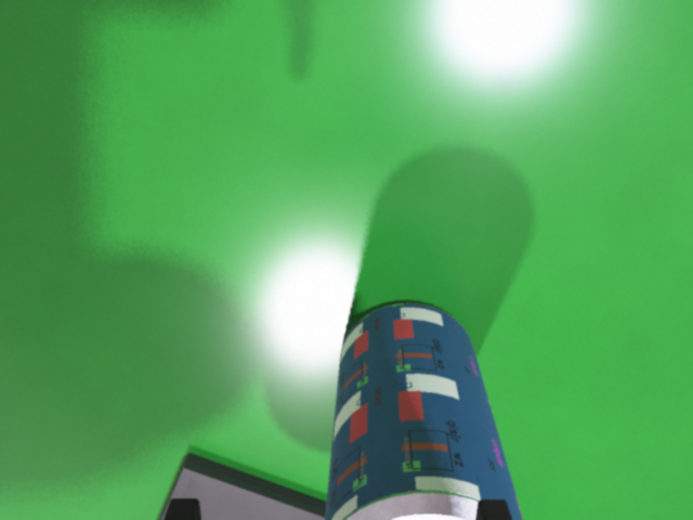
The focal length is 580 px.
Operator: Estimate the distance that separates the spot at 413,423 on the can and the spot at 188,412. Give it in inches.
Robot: 6.2
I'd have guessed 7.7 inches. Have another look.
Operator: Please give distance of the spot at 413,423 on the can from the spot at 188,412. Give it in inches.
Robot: 6.2
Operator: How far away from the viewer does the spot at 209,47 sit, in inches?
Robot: 9.1
